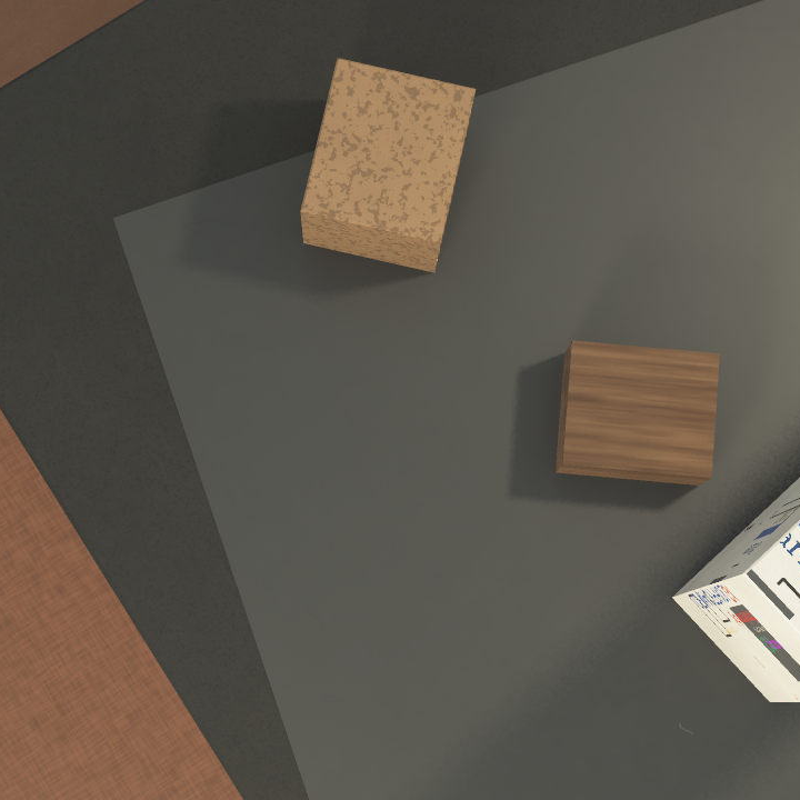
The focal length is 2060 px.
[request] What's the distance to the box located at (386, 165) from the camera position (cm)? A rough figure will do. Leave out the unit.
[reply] 85
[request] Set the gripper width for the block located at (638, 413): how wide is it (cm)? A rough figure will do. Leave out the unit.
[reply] 6
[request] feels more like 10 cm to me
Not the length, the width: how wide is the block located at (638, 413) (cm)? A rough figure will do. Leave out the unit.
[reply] 6
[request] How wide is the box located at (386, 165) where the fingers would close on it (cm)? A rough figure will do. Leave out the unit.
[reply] 6
